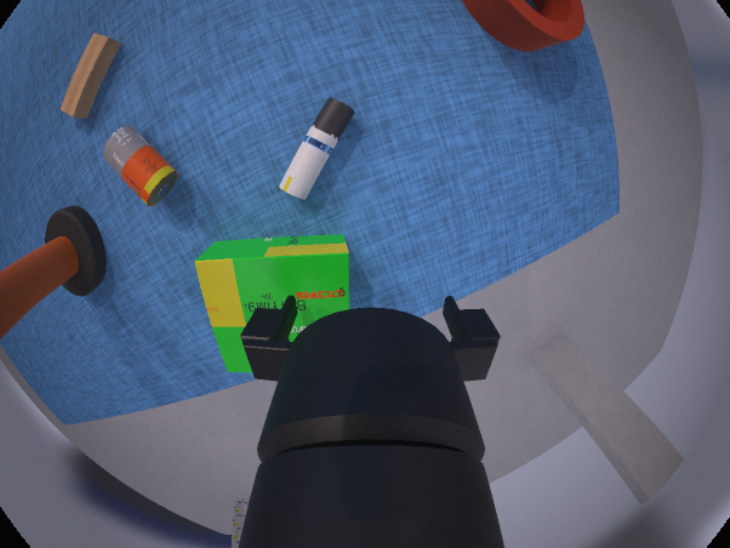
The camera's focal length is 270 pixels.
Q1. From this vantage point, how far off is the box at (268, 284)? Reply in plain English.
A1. That's 17 centimetres.

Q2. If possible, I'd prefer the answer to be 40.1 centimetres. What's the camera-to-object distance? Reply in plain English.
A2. The camera is 17 centimetres from the box at (268, 284).

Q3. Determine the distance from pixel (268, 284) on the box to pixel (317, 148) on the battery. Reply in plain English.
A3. roughly 9.3 centimetres

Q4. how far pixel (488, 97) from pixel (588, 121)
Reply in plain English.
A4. Roughly 14.3 centimetres in a straight line.

